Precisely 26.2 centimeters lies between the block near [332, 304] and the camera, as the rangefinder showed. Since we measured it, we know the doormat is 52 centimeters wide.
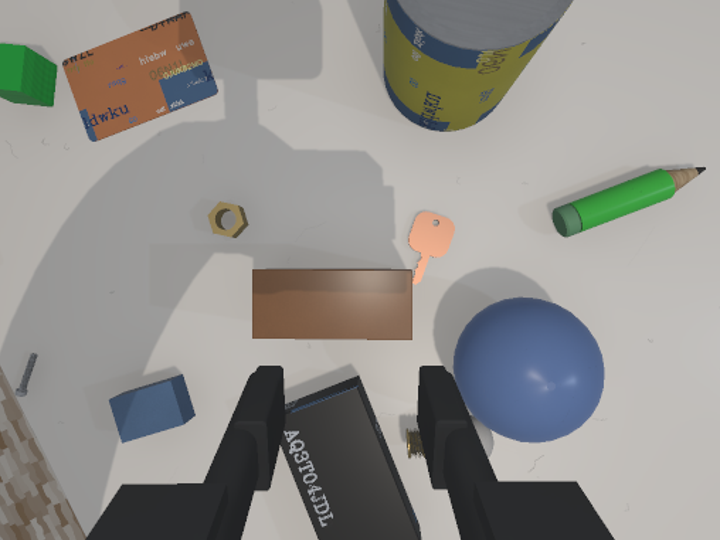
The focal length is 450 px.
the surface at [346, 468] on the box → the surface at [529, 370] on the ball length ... 13.7 centimeters
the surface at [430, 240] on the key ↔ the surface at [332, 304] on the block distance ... 9.3 centimeters
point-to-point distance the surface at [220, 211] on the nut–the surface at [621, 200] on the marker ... 26.6 centimeters
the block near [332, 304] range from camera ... 26.2 centimeters
